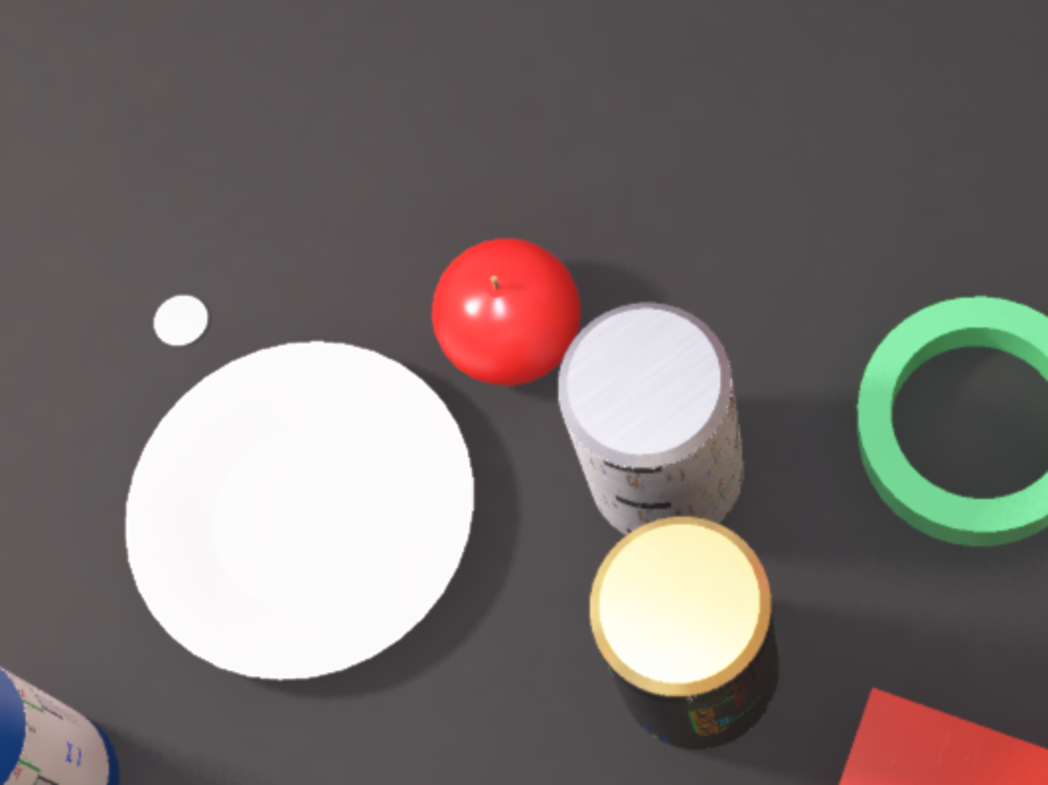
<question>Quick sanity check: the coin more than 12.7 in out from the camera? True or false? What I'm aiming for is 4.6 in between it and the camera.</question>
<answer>True</answer>
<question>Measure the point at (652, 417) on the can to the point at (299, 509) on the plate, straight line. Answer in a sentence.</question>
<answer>Measured point to point, the point at (652, 417) on the can and the point at (299, 509) on the plate are 7.8 in apart.</answer>
